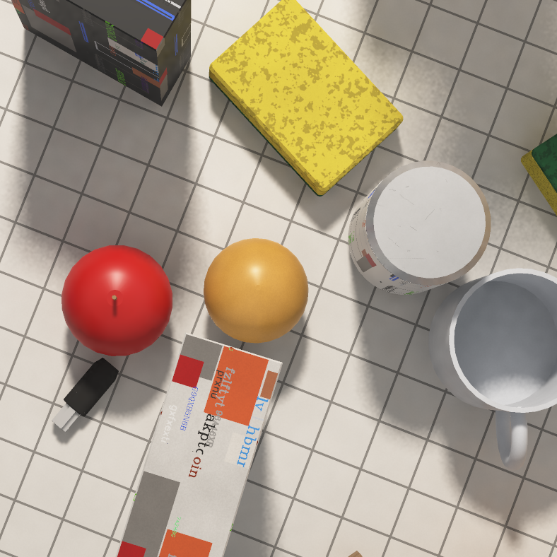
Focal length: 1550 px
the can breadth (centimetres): 7.3
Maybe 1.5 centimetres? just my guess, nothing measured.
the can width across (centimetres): 7.3
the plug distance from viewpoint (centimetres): 99.8
